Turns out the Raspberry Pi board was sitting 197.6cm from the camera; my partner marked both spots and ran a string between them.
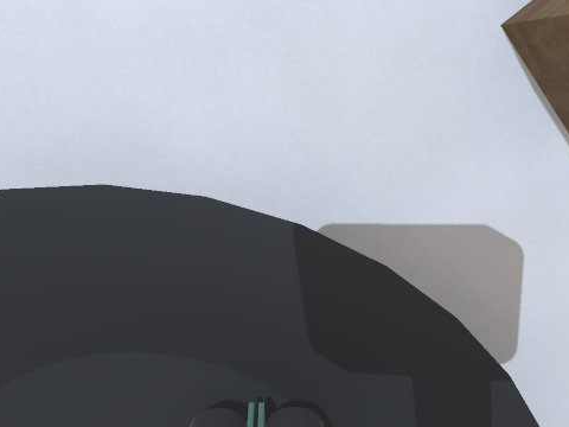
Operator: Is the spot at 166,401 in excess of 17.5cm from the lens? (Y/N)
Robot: N
